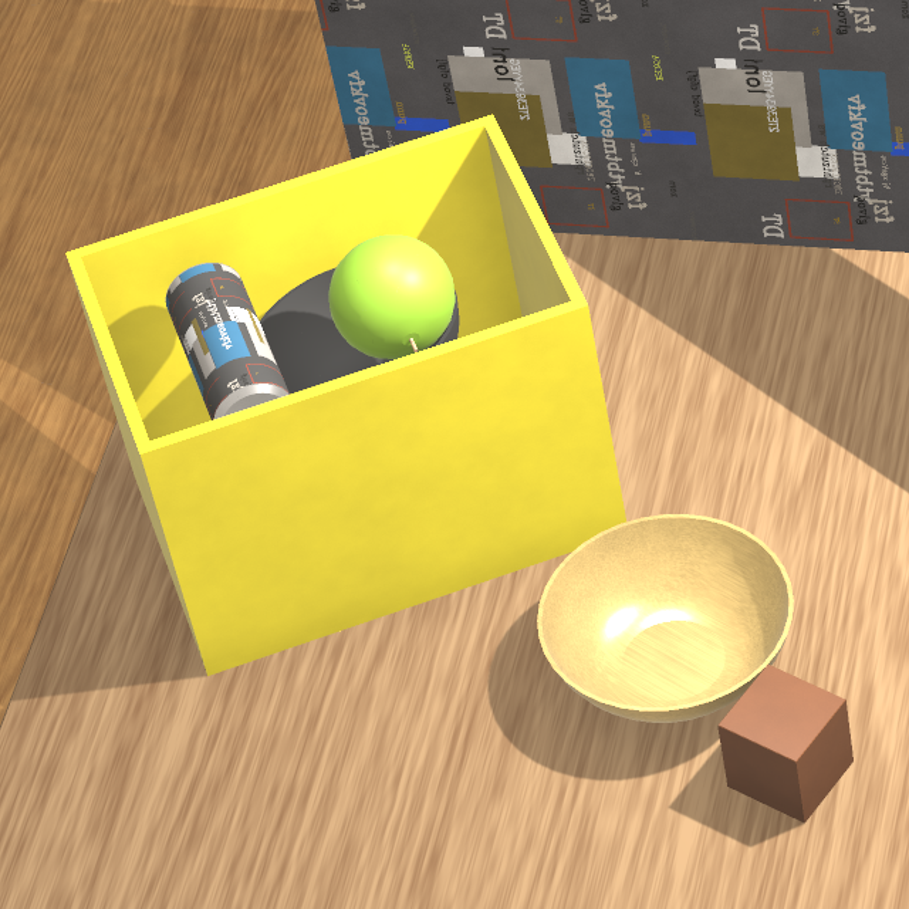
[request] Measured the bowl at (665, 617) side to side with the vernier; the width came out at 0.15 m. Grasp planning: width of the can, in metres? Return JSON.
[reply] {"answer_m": 0.05}
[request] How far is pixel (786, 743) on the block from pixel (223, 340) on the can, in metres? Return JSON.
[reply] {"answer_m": 0.44}
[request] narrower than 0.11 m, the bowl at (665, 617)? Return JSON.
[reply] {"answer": false}
